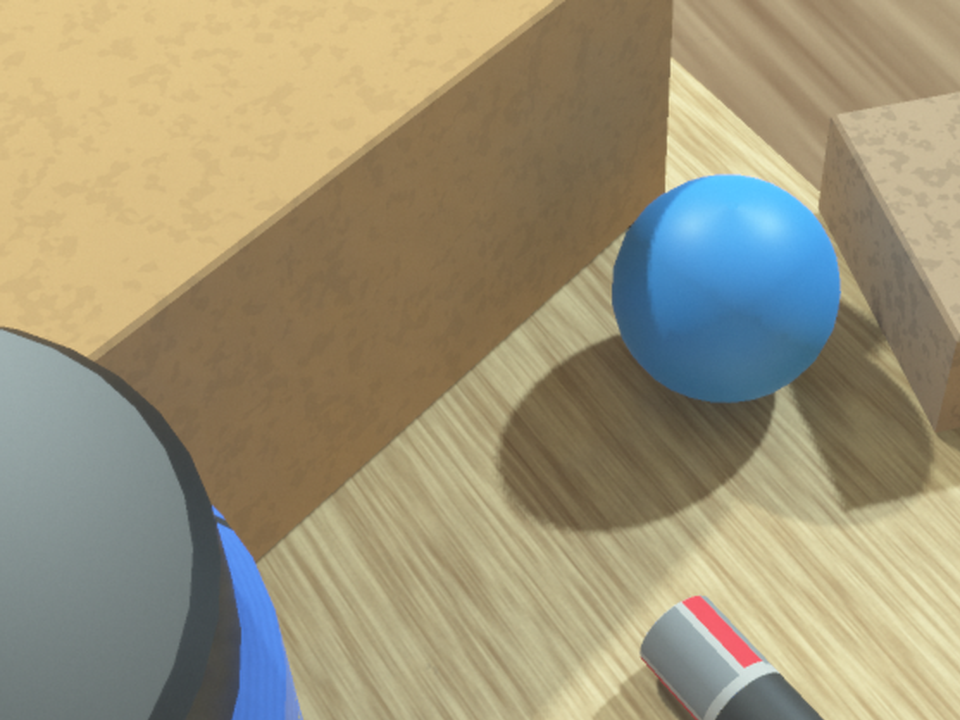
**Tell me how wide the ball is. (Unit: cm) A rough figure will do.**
Approximately 4 cm.

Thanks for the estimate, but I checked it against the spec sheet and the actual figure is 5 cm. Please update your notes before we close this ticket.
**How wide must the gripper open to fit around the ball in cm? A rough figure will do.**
5 cm.

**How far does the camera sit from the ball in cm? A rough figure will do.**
Approximately 36 cm.

